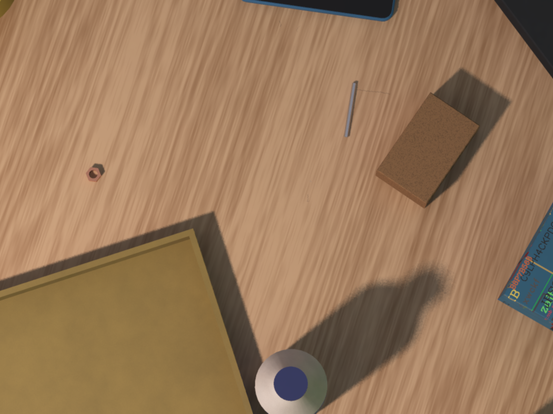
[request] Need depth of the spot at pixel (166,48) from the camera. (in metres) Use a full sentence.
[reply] The range from the camera to the spot at pixel (166,48) is 2.16 meters.
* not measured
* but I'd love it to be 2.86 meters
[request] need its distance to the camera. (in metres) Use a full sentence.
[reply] In camera coordinates, the spot at pixel (166,48) has a depth of 2.16 meters.
